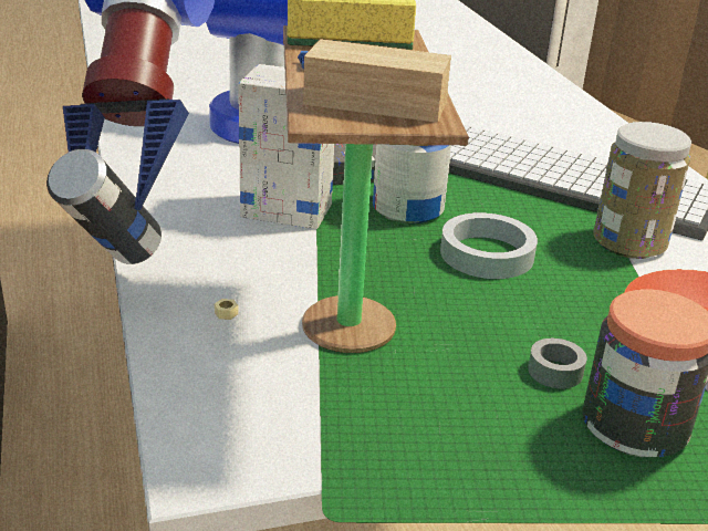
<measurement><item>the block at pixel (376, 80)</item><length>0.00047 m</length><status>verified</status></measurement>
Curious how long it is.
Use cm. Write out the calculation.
0.00047 m can't be right, so I'll go by the picture.
Depth ~ 65.1 cm
Edge pixels: (305, 71), (447, 89)
Span in pixels = sqrt((447 - 305)**2 + (89 - 71)**2) = 143 px
Focal length ~ 930 px
Real span = depth * span in pixels / focal length = 65.1 * 143 / 930 = 10.0 cm
